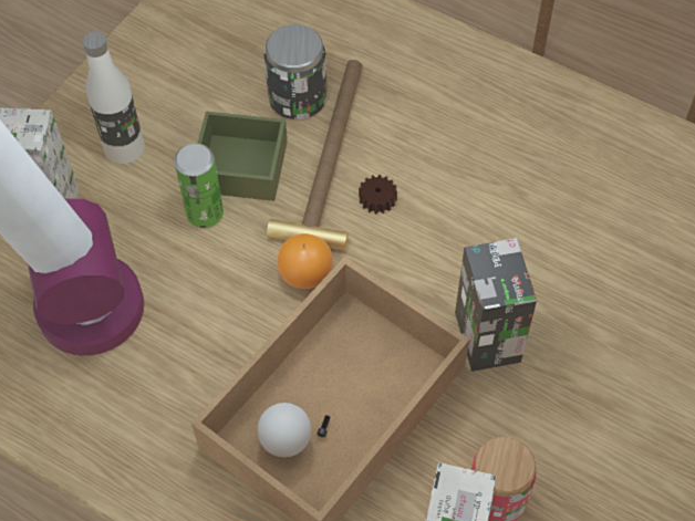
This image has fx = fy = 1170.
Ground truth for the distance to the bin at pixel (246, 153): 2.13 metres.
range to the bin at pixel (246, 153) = 2.13 metres
